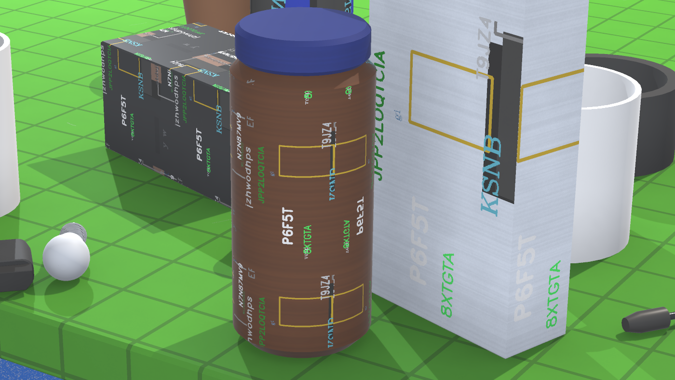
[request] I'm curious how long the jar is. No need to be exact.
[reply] 15 centimetres
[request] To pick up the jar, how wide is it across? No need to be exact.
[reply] 6 centimetres
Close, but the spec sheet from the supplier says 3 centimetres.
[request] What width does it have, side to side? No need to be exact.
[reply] 3 centimetres
